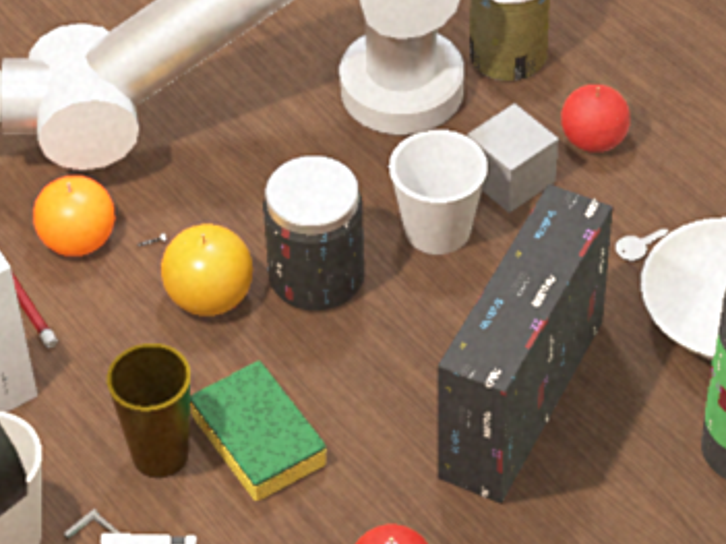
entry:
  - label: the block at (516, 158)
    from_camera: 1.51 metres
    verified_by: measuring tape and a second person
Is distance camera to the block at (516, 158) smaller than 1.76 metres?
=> Yes
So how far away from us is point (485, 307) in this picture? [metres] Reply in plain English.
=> 1.34 metres.
